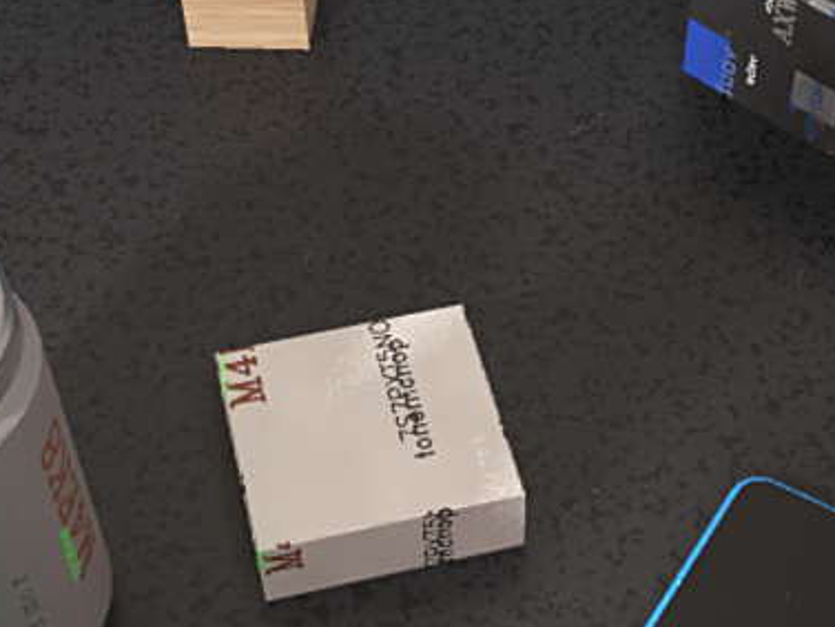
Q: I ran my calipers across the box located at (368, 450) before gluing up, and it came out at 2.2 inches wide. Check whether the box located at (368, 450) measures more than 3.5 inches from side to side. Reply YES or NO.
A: NO.
